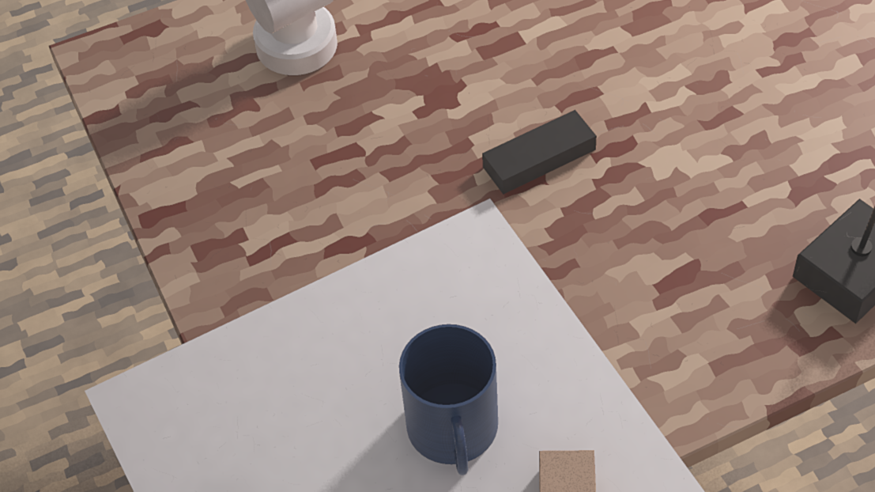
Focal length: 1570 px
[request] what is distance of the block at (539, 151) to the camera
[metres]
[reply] 1.71 meters.
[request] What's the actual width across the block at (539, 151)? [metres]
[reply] 0.05 meters.
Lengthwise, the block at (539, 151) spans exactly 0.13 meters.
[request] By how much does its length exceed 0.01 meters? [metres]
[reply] 0.12 meters.
